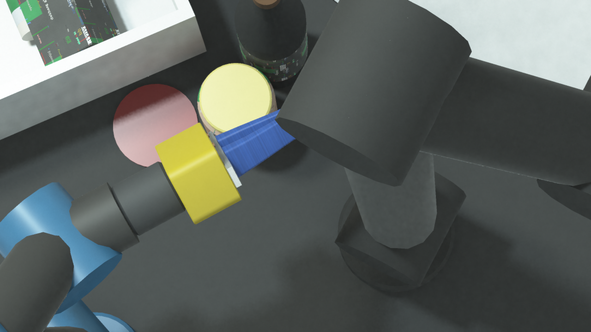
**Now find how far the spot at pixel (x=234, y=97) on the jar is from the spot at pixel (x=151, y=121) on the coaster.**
Approx. 164 millimeters.

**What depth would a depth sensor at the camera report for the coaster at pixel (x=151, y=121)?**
Approx. 1915 millimeters.

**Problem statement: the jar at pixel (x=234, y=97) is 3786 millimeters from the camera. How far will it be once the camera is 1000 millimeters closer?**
2786 millimeters.

